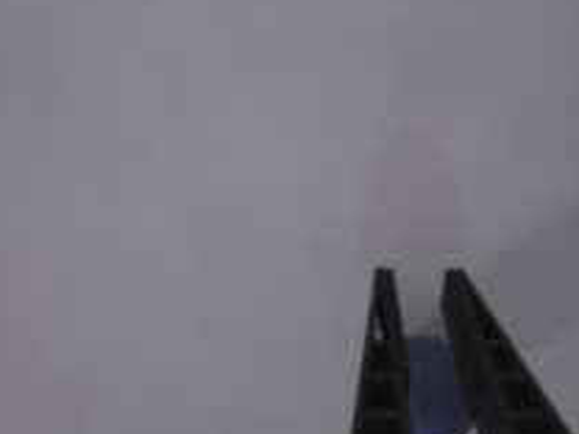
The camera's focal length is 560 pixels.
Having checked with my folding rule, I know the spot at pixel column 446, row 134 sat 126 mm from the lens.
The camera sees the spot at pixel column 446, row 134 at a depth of 126 mm.
